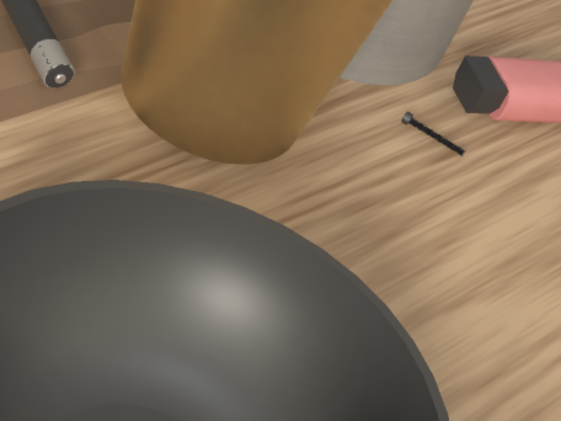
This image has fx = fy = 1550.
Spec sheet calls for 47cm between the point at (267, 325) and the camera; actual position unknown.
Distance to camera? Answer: Around 42.6cm.
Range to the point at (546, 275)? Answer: I'd say 52cm.
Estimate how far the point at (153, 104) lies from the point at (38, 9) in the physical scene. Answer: ~5.2cm
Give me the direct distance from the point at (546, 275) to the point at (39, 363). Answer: About 19.1cm.
